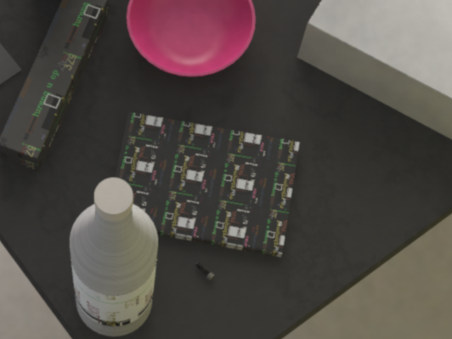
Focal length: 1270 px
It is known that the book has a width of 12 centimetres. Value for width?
12 centimetres.
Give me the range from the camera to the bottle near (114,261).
About 101.2 centimetres.
